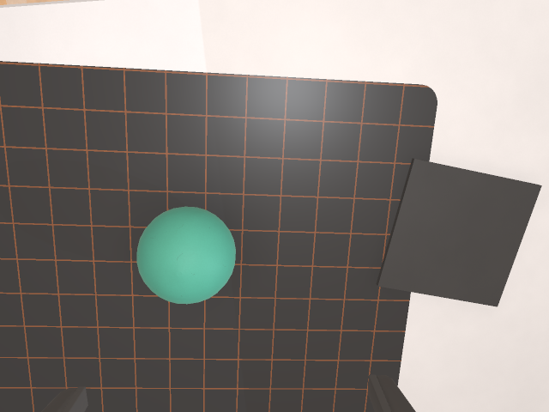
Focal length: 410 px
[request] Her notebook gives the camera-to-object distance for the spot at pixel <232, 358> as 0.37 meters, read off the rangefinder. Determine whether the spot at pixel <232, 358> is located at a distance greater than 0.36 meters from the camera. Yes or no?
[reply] yes
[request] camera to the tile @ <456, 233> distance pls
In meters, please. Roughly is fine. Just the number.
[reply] 0.35
